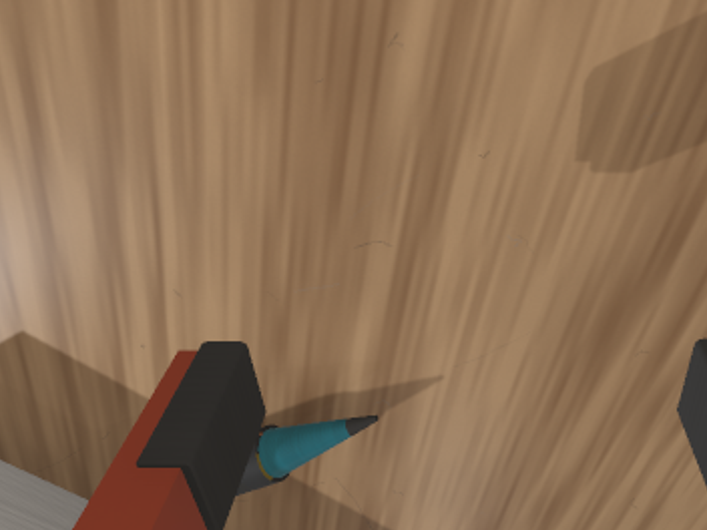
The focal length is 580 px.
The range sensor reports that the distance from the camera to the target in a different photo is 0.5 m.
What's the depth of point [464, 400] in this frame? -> 0.181 m.
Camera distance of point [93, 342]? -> 0.193 m.
